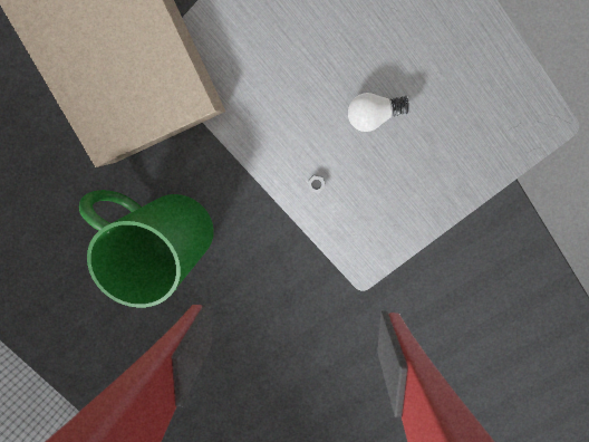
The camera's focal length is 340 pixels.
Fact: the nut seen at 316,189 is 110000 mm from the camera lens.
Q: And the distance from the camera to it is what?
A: Roughly 343 mm. The 110000 mm figure must have the wrong number or unit.
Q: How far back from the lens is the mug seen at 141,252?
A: 355 mm.
